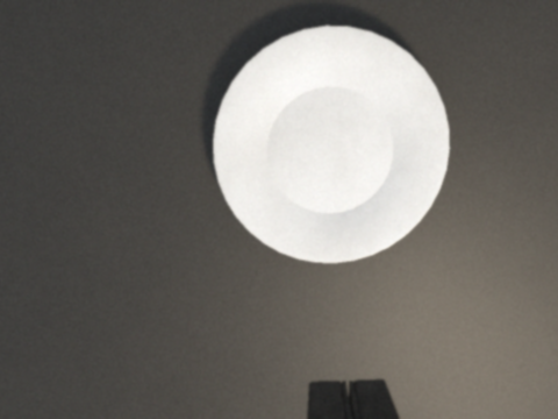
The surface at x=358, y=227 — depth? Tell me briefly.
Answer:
The surface at x=358, y=227 sits about 27.6 cm away.
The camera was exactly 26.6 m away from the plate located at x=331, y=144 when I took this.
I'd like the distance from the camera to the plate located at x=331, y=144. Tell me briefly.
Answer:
I think there's been a mix-up: it looks like 26.6 cm, not 26.6 m.
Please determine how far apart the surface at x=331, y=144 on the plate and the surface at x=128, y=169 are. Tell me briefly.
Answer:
I'd say 15.3 cm.
